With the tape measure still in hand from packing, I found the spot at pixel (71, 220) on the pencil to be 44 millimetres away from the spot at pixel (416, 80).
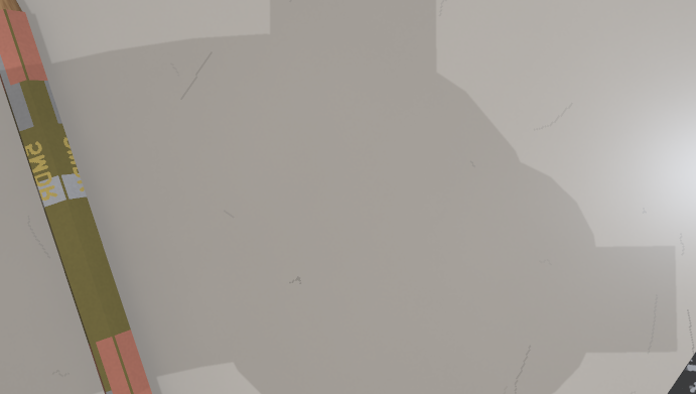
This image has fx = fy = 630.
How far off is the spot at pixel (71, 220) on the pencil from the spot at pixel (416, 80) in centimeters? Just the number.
4.4

